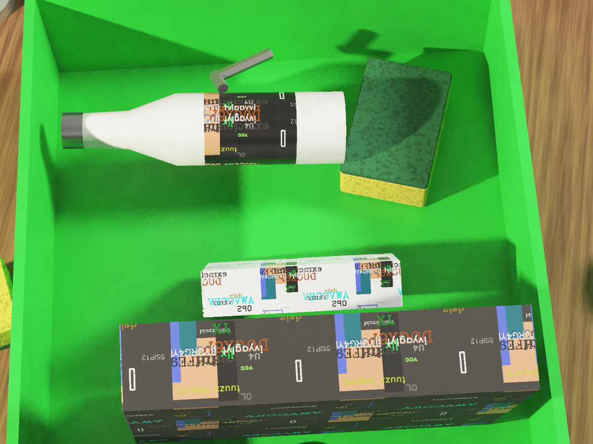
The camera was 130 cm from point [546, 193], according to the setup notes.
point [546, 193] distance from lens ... 130 cm
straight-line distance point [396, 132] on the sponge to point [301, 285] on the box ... 19 cm
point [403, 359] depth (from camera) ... 102 cm
